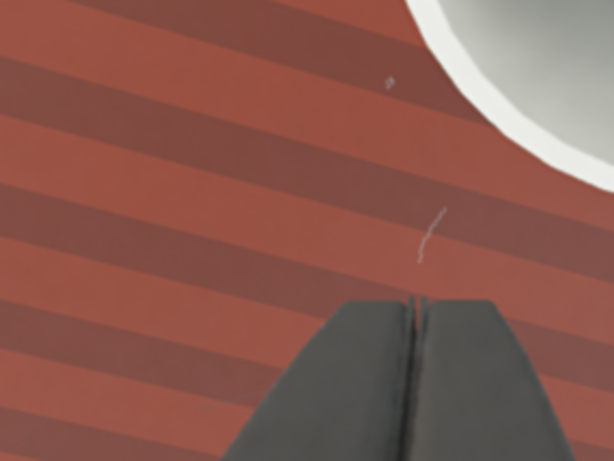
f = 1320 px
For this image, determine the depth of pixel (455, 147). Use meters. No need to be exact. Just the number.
0.27
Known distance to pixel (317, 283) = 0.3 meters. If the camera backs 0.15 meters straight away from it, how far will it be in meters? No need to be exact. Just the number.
0.45
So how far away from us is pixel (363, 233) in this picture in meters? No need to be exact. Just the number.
0.29
